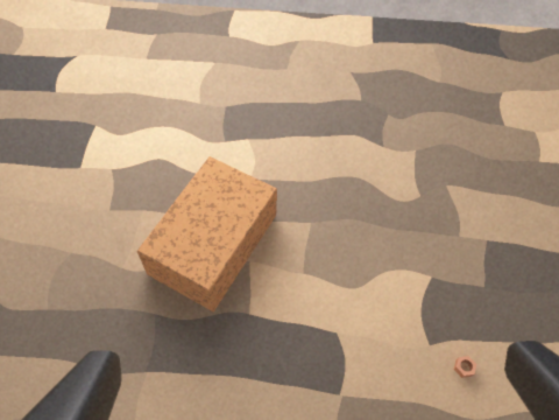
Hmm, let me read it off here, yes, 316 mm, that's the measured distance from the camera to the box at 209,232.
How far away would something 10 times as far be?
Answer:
3160 mm.
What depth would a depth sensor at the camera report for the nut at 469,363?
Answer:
313 mm.
